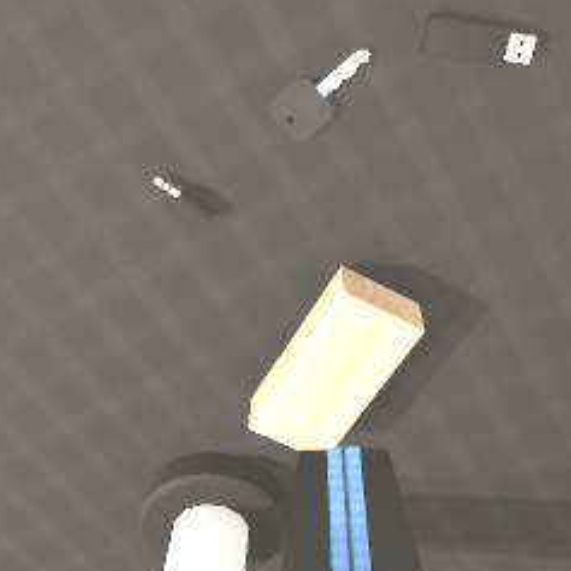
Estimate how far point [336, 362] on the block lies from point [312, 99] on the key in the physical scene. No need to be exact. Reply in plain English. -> Around 14 centimetres.
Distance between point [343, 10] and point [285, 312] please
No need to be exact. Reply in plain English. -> Approximately 16 centimetres.
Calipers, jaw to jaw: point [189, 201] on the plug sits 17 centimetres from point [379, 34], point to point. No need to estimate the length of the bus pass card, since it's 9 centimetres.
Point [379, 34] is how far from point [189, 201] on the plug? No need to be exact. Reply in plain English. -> No need to estimate: it's 17 centimetres.
